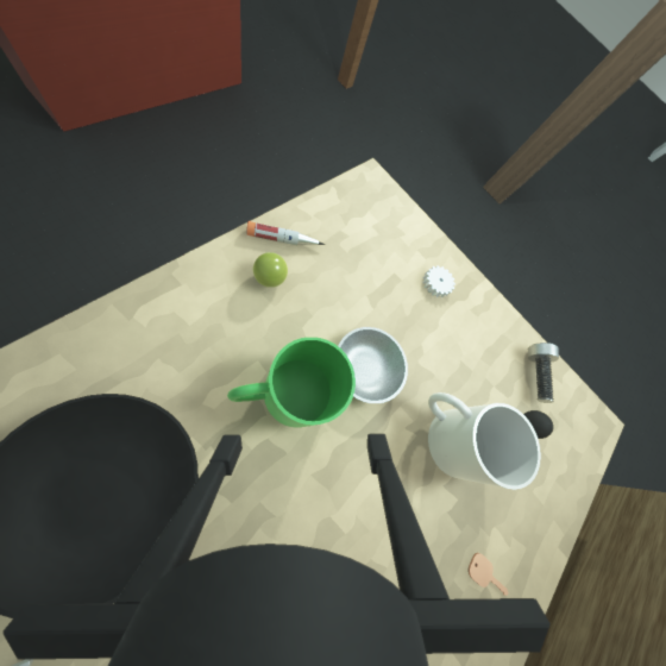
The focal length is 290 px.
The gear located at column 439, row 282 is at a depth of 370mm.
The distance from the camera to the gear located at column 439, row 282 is 370mm.
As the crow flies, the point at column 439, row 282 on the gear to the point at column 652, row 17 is 1145mm.
